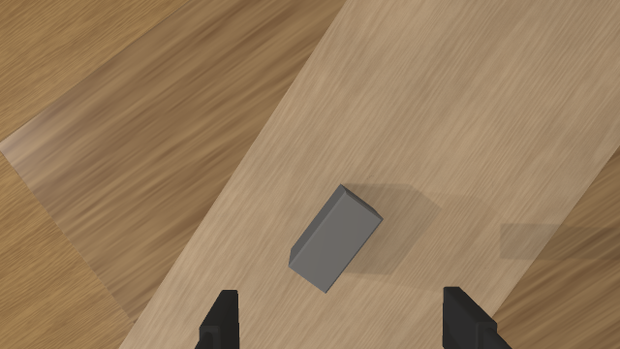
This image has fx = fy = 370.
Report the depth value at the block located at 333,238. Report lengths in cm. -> 22.2 cm.
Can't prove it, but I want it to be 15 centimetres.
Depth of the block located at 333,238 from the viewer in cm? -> 22.2 cm.
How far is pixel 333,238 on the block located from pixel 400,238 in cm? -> 6.4 cm.
